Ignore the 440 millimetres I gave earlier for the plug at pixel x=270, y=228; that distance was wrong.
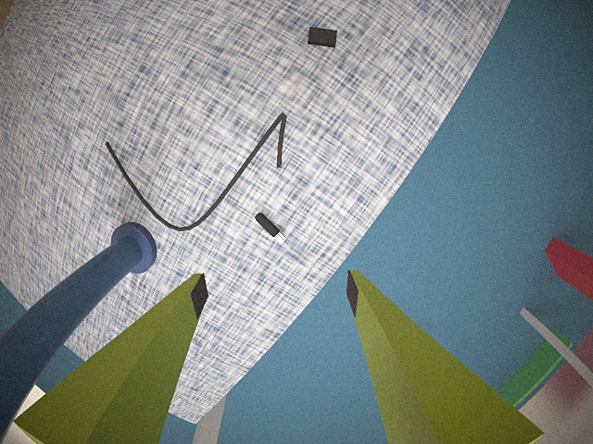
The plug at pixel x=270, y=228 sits 378 millimetres from the camera.
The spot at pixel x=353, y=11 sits 296 millimetres from the camera.
